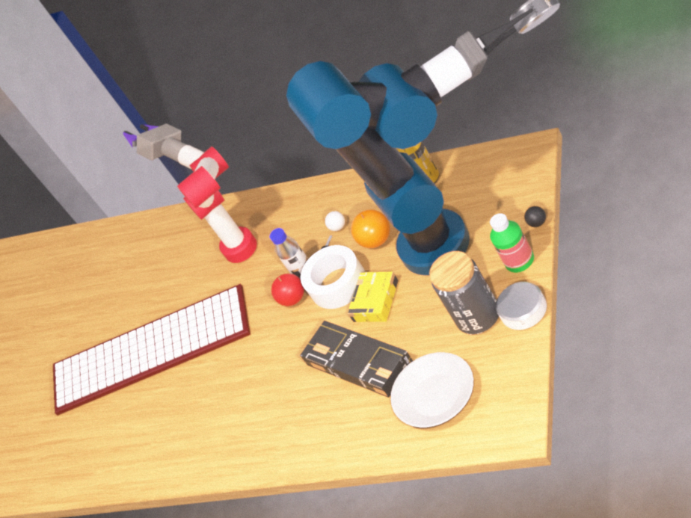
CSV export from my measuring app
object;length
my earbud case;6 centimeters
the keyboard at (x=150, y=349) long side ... 43 centimeters
